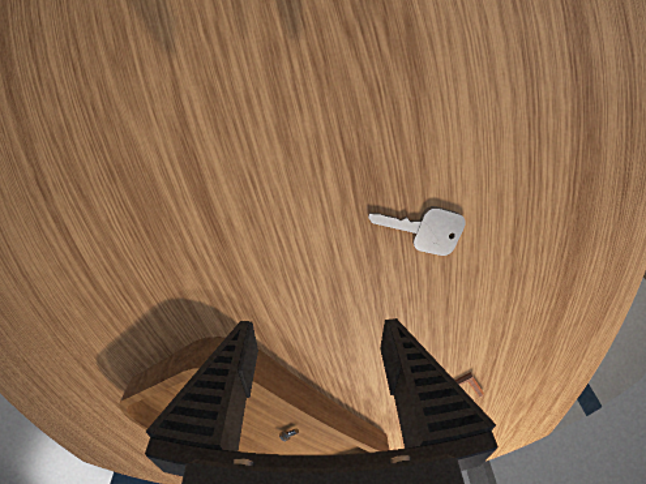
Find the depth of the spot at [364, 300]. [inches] 7.3
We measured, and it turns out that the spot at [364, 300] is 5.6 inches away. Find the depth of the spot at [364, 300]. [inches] 5.6
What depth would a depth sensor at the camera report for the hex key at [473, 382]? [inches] 7.1
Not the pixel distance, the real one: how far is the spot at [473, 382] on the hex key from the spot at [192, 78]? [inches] 9.3
